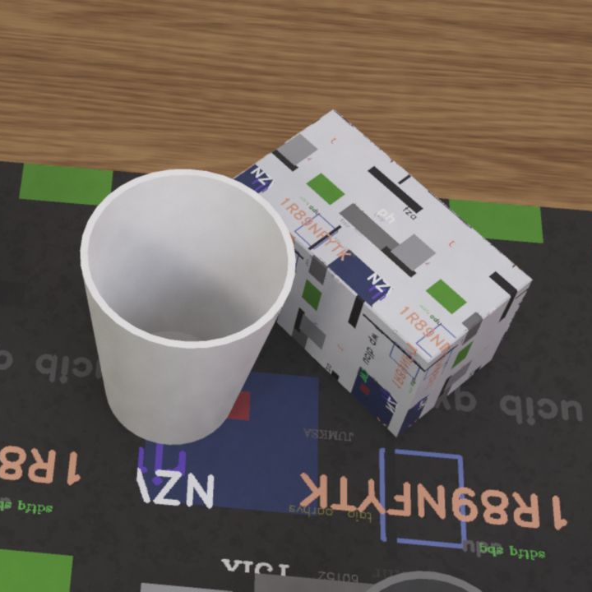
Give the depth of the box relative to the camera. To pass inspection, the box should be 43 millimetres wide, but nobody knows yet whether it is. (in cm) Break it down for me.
Actual span ~ 9.7 cm
Edges: (294, 339), (433, 195)
Span in pixels = sqrt((433 - 294)**2 + (339 - 195)**2) = 200 px
Focal length ~ 1470 px
Distance from the camera = focal length * actual span / span in pixels = 1470 * 9.7 / 200 = 71.3 cm
